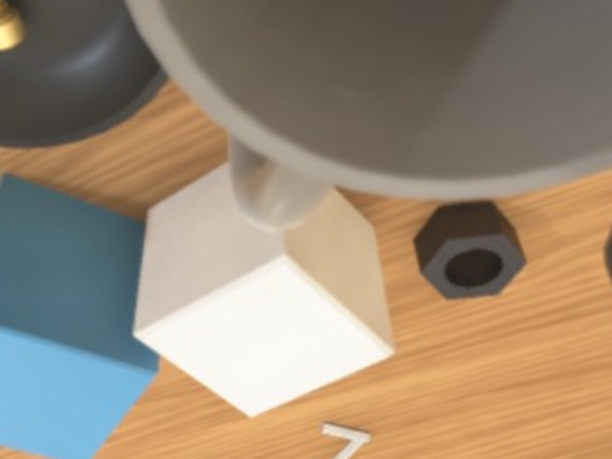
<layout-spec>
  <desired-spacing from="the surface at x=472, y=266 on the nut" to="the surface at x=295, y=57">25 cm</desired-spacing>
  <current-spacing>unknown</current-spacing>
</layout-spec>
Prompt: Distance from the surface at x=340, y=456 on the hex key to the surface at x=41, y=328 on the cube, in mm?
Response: 166

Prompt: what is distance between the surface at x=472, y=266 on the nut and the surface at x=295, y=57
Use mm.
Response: 153

